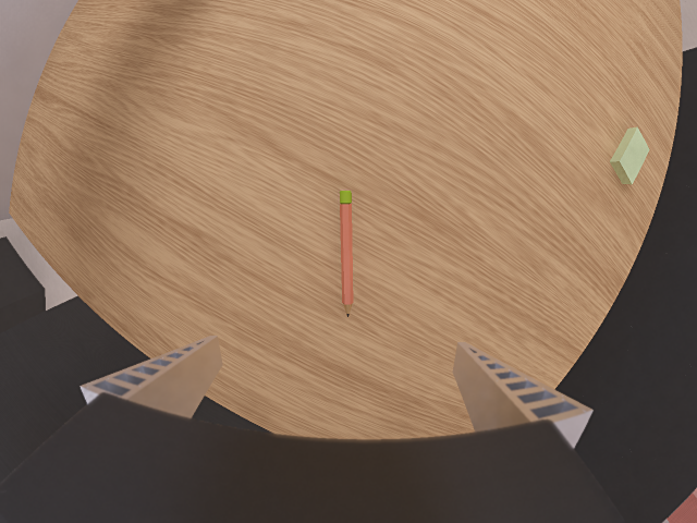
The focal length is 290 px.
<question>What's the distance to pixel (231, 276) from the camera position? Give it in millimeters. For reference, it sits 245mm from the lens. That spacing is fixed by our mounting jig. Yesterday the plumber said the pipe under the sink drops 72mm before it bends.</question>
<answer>245</answer>
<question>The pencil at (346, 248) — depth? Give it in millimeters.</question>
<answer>225</answer>
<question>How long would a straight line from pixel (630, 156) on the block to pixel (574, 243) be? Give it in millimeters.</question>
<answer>118</answer>
